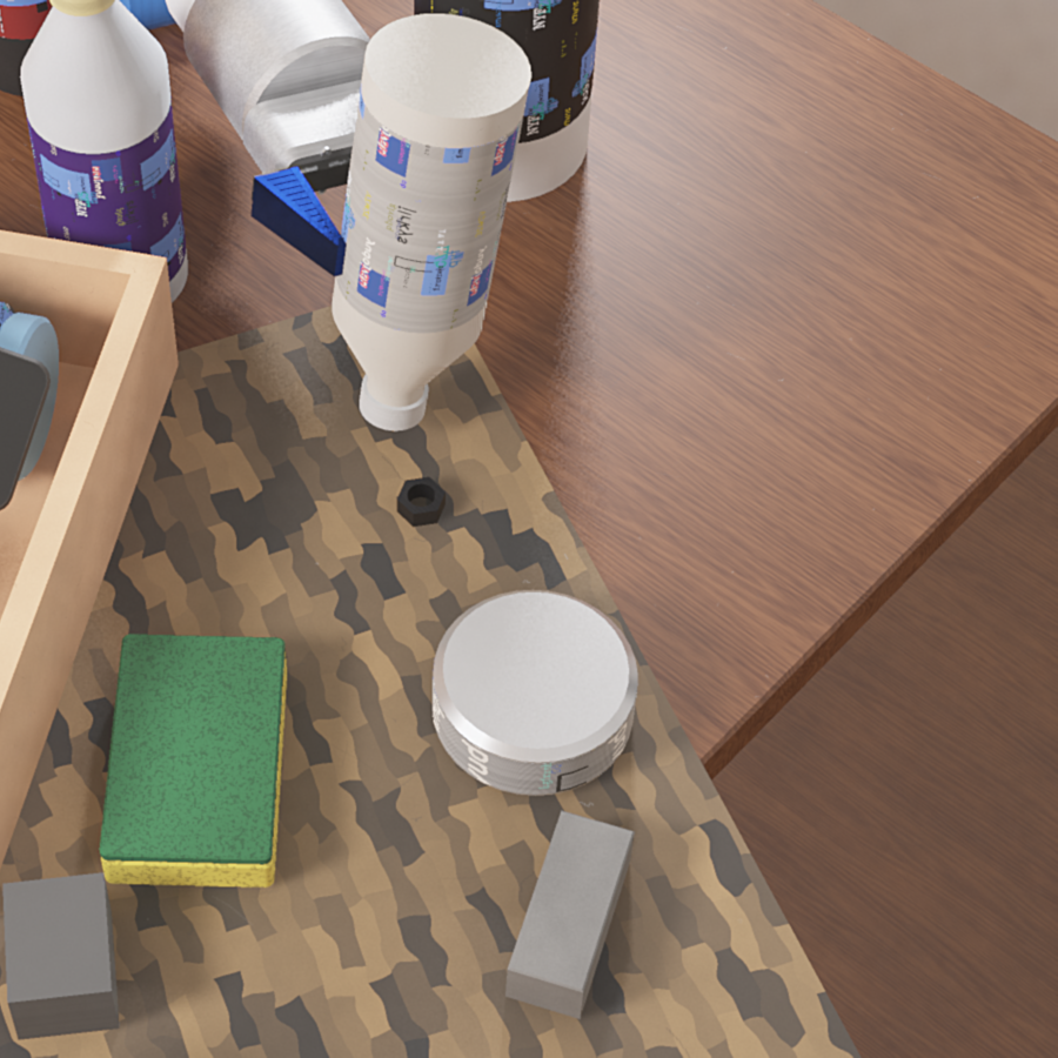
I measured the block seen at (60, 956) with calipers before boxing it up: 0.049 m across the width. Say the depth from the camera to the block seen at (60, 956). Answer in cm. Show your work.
Real size ≈ 4.9 cm (your figure)
Edges: (5, 960), (113, 952)
Apparent size = √((113 - 5)² + (960 - 952)²) = 108 px
Focal length ≈ 2550 px
Distance from the camera = focal length × real size / apparent size = 2550 × 4.9 / 108 = 115.7 cm
